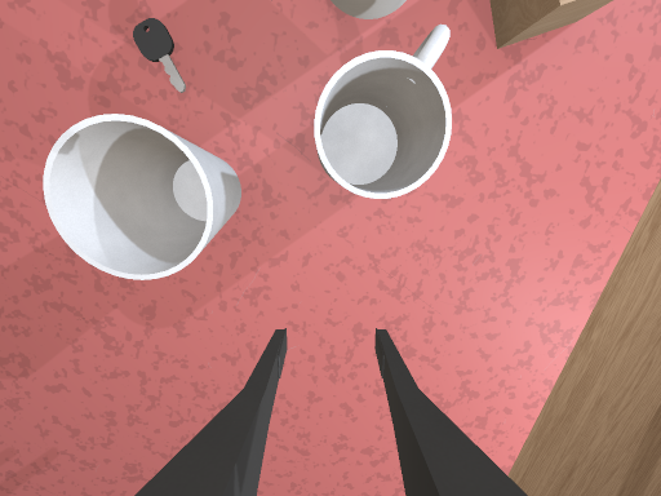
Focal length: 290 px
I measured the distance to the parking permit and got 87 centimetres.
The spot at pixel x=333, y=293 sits 27.3 centimetres from the camera.
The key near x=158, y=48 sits 21.5 centimetres from the camera.
